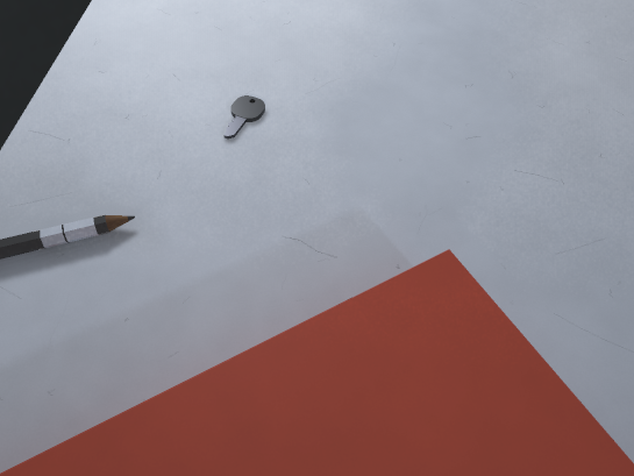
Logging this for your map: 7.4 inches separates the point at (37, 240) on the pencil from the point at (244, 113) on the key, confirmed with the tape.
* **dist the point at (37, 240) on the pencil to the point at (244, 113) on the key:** 7.4 inches
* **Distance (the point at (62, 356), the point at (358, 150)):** 10.2 inches
